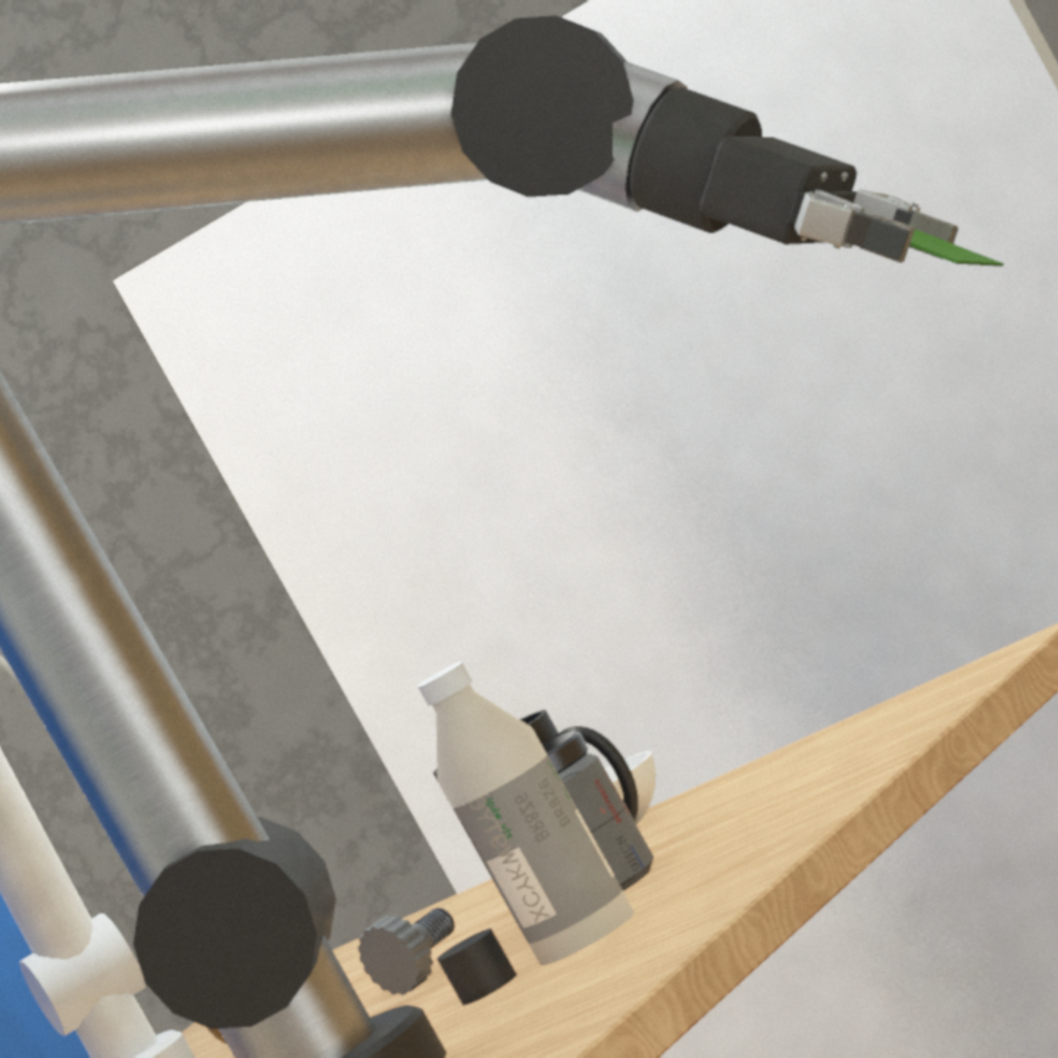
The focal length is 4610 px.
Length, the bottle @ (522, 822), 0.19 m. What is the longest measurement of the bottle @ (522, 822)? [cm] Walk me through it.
Physical size = 19.0 cm, as given
No estimate is needed, so the answer is 19.0 cm.
